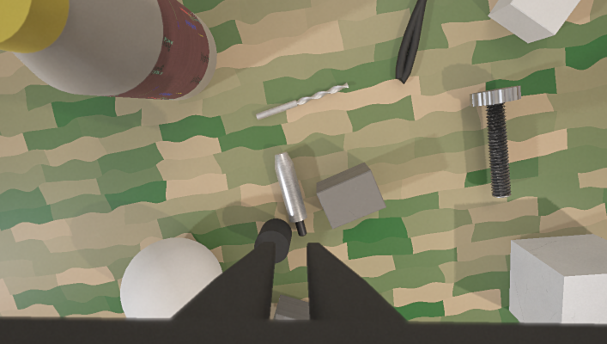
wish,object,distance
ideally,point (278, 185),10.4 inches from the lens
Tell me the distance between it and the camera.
approximately 8.5 inches
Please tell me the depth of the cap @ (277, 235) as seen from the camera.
approximately 7.8 inches
